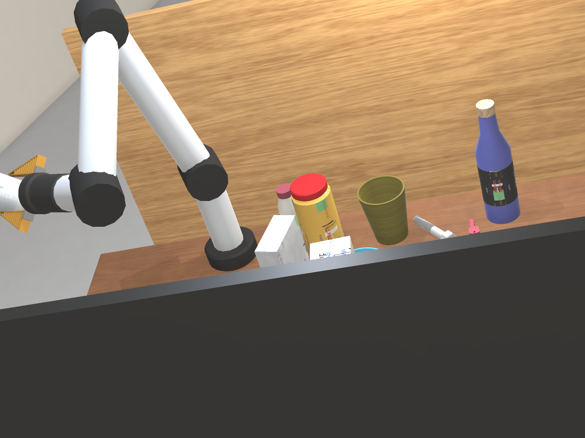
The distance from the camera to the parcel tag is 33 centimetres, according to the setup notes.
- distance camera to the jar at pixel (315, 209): 173 centimetres
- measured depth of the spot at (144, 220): 229 centimetres
